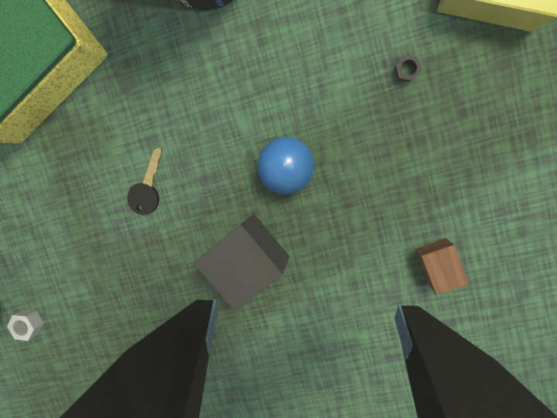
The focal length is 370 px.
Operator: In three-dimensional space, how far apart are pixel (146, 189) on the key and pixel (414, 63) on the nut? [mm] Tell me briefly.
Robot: Roughly 186 millimeters in a straight line.
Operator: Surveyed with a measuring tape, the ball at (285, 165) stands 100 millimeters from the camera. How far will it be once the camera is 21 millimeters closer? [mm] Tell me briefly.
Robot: That comes to 79 millimeters.
